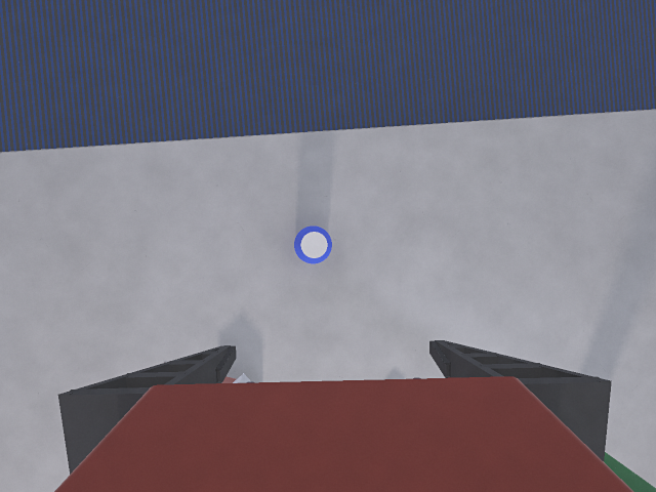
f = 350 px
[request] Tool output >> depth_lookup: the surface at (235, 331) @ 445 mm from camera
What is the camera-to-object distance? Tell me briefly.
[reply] Using the given value, 445 mm.
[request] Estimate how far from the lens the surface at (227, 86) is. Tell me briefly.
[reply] That's 1042 mm.
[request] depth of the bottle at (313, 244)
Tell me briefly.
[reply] Depth: 346 mm.
